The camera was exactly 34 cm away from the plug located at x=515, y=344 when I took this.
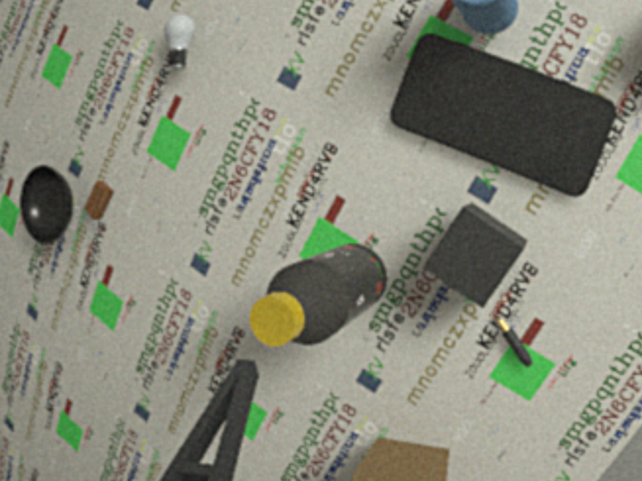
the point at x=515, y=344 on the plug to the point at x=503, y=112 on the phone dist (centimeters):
14.1
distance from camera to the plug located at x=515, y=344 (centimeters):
34
